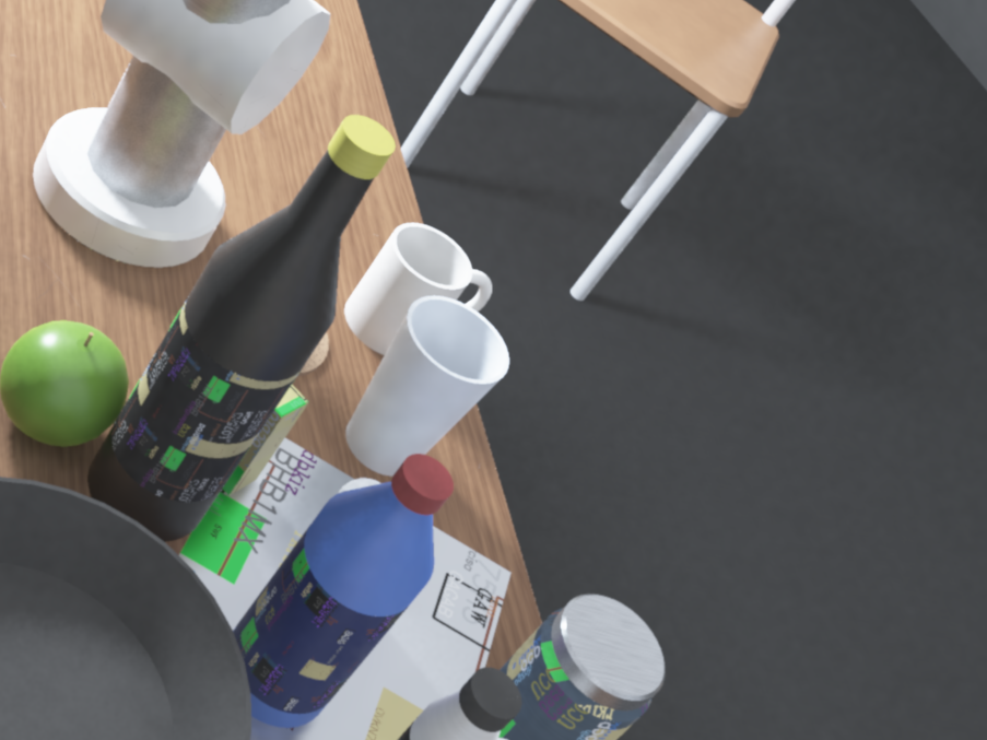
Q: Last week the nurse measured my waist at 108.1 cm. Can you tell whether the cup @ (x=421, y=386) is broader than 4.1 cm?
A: Yes.
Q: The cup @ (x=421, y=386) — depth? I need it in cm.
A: About 103 cm.
